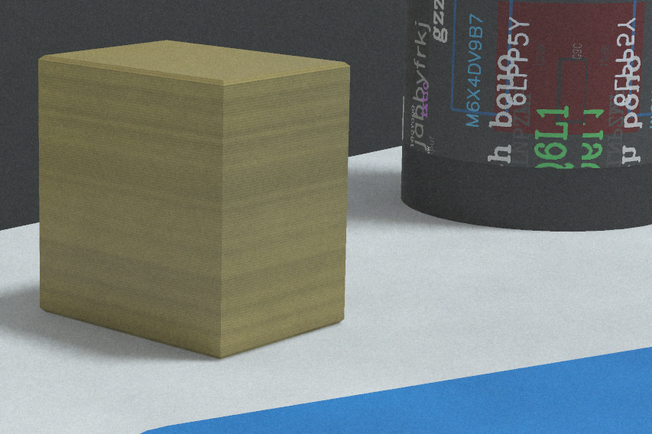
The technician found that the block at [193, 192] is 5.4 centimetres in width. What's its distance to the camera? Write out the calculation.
True size = 5.4 cm (as stated)
Opposite edges: (39, 196), (346, 203)
Size in pixels = sqrt((346 - 39)^2 + (203 - 196)^2) = 307 px
Focal length: about 1900 px
Distance from the camera = focal length * true size / size in pixels = 1900 * 5.4 / 307 = 33.4 cm
